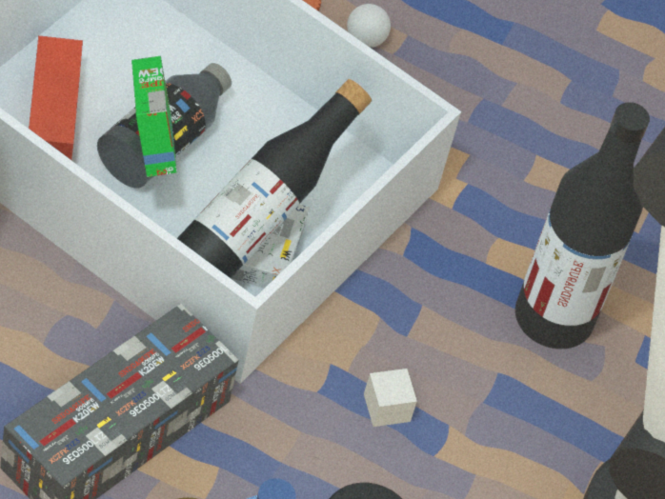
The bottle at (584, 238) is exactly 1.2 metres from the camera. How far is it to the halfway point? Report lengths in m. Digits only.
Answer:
0.6
